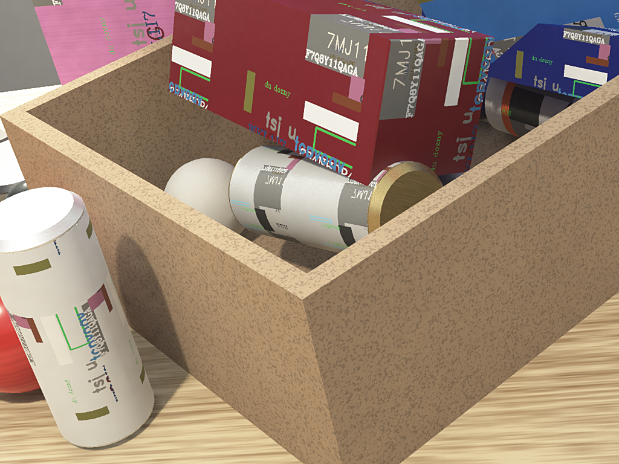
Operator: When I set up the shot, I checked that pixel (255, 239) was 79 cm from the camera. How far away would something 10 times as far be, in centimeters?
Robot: 790 cm
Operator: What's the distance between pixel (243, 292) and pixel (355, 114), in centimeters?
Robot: Approximately 12.6 cm
